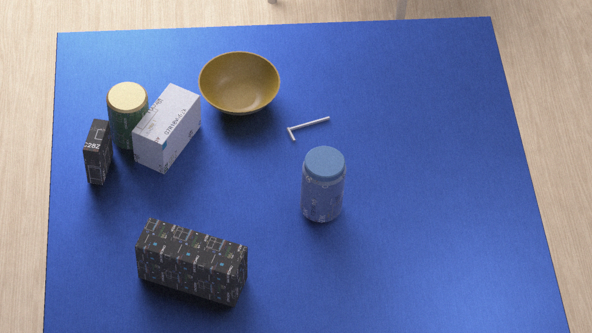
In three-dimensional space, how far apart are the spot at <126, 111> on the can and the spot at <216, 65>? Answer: ~0.25 m.
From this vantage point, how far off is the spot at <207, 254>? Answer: ~1.98 m.
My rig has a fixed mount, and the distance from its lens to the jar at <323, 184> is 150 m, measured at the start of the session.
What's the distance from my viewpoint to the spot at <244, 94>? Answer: ~2.31 m.
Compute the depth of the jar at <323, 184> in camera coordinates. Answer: About 2.05 m, going by the photo. Is 150 m a typo?
